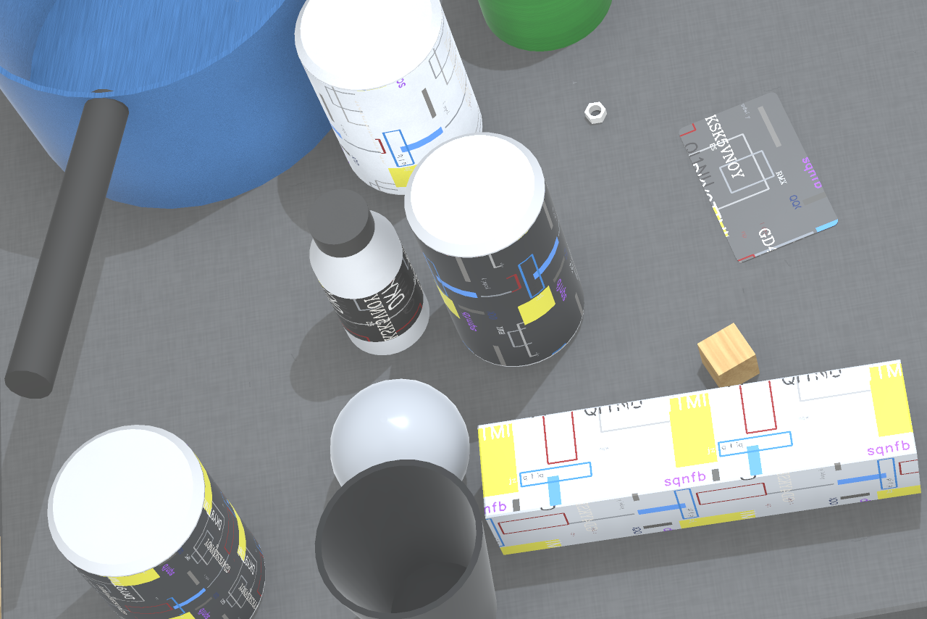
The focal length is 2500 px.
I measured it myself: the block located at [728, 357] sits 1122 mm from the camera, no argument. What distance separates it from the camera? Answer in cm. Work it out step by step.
Distance from the camera = 112.2 cm (as stated)
So the depth is 112.2 cm.
